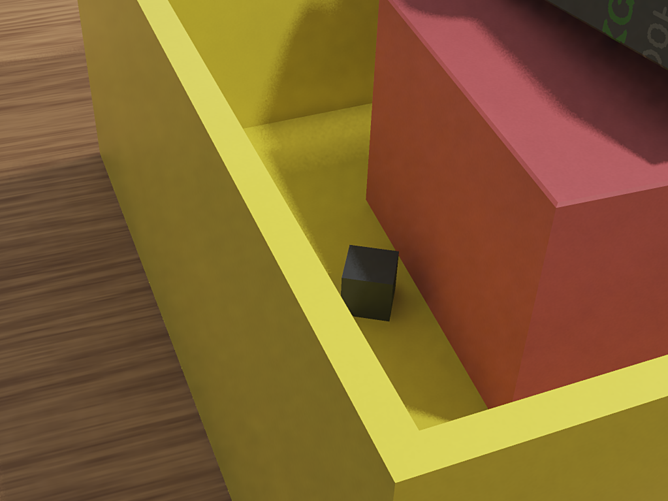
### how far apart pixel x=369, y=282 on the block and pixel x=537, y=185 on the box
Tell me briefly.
Looks like 8.6 centimeters.

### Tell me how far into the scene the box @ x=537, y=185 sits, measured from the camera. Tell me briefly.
About 23.9 centimeters.

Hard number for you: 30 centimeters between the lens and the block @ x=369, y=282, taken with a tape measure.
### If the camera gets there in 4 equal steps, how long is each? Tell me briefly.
That comes to 7.5 centimeters.

